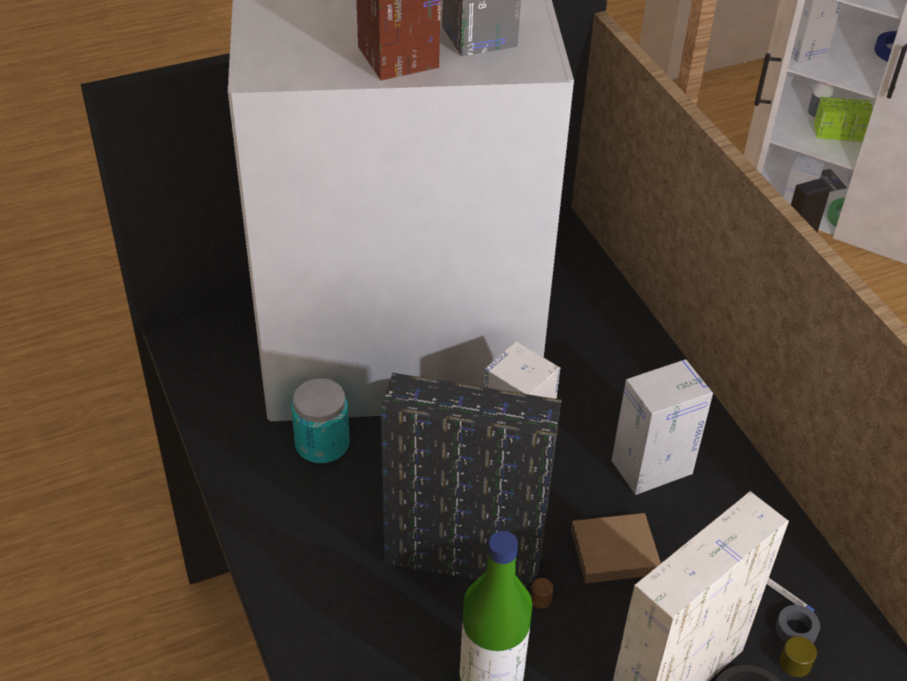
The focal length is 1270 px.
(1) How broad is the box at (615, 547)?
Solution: Approx. 0.1 meters.
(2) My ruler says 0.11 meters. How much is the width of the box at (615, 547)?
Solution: 0.11 meters.
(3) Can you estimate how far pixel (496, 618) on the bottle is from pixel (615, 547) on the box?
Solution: Approx. 0.35 meters.
